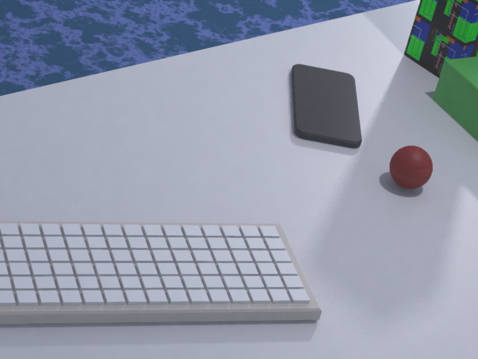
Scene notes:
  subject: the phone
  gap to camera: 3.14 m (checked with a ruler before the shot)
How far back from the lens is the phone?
3.14 m

